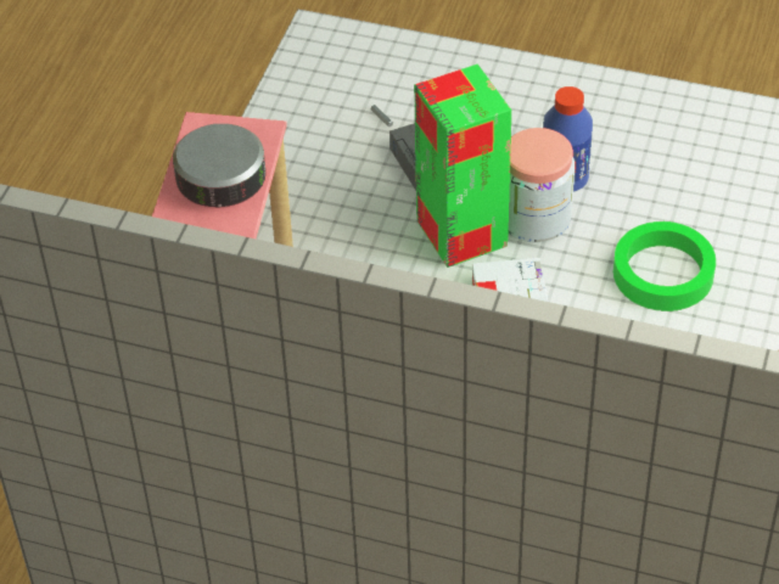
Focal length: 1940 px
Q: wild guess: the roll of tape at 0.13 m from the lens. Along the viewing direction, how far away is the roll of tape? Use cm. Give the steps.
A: Real size ≈ 10.1 cm
Opposite edges: (614, 266), (715, 266)
Size in the image = 715 - 614 = 101 px
Depth = focal length · real size / size in the image = 1940 · 10.1 / 101 = 194.0 cm
